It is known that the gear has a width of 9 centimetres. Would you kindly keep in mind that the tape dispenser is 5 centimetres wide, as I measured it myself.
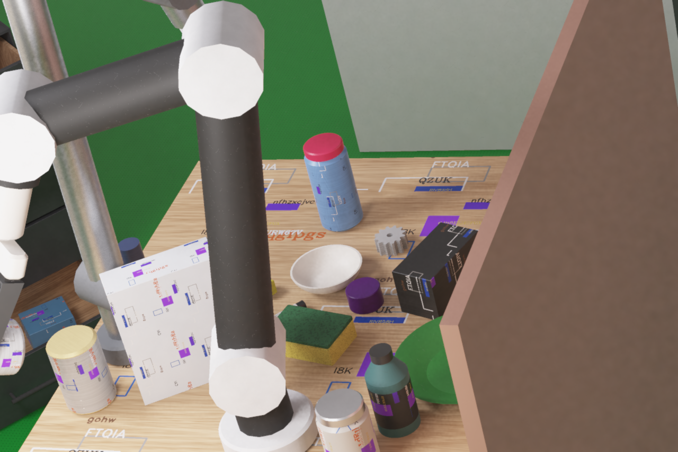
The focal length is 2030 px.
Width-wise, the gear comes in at 9 centimetres.
